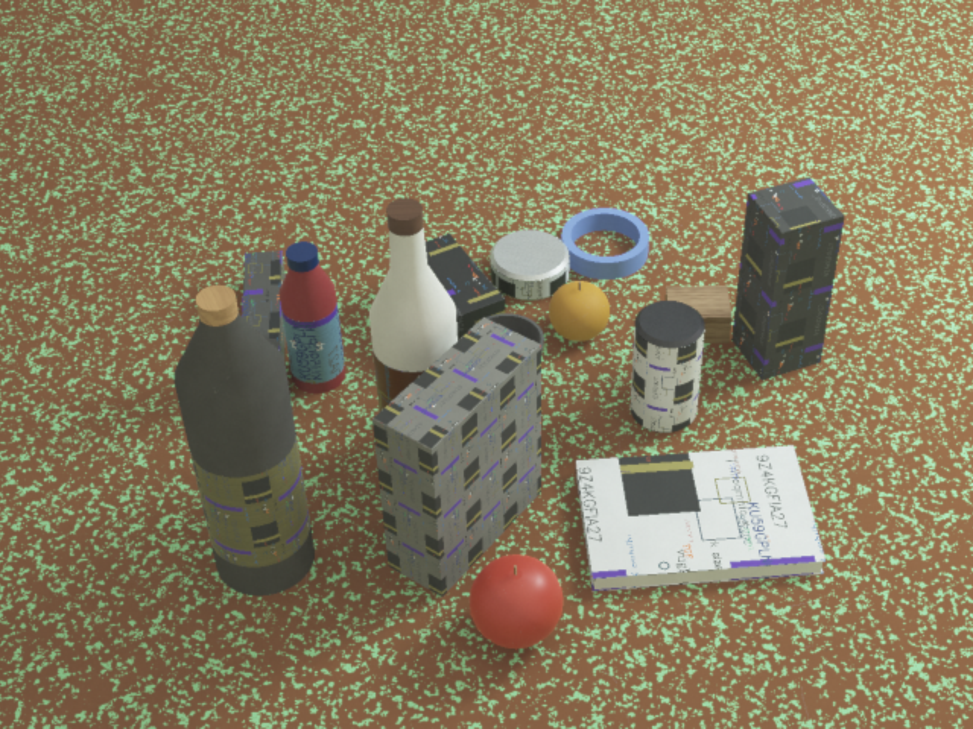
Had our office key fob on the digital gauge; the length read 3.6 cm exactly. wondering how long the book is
Looks like 21 cm.
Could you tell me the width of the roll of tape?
The roll of tape: about 9 cm.
